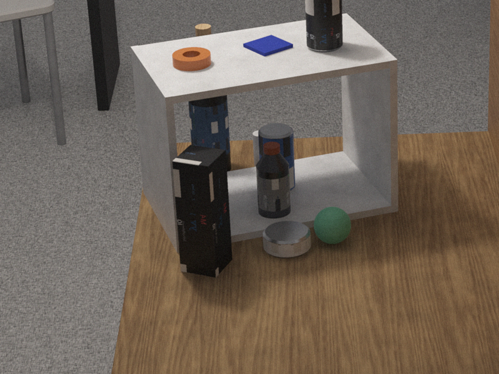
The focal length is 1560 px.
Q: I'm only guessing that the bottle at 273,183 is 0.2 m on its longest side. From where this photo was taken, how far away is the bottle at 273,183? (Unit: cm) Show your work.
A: Actual size: about 14.3 cm
Opposite edges: (271, 141), (274, 218)
Size in the image = sqrt((274 - 271)^2 + (218 - 141)^2) = 77 px
Depth = focal length * actual size / size in the image = 1560 * 14.3 / 77 = 289.7 cm
